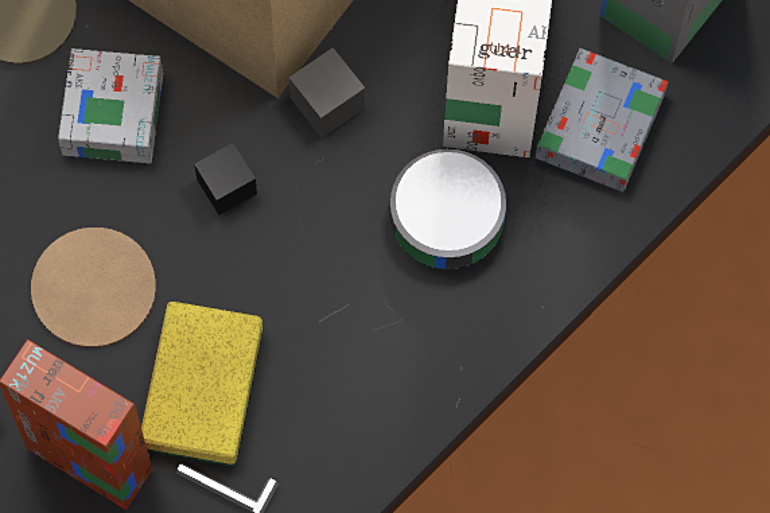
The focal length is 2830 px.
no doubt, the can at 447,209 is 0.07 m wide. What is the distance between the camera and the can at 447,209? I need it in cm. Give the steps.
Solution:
True size = 7.0 cm (as stated)
Edge pixels: (391, 209), (505, 209)
Apparent size = 505 - 391 = 114 px
Depth = focal length × true size / apparent size = 2830 × 7.0 / 114 = 173.8 cm
